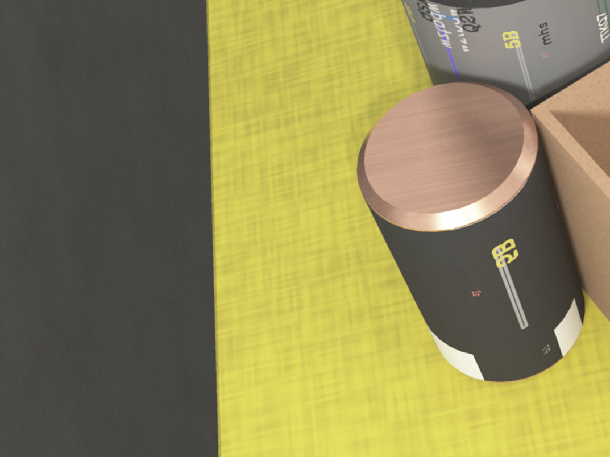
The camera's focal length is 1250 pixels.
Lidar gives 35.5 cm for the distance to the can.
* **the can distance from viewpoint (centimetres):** 35.5
